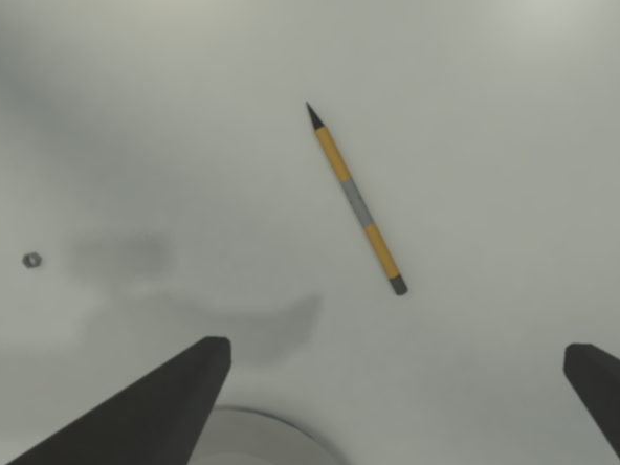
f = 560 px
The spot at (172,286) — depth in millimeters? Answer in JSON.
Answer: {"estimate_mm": 393}
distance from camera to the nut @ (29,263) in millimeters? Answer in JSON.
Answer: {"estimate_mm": 396}
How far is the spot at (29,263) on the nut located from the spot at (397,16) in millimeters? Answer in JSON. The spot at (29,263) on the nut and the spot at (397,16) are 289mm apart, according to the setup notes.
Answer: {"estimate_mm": 289}
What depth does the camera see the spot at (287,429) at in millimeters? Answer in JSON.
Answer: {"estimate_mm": 390}
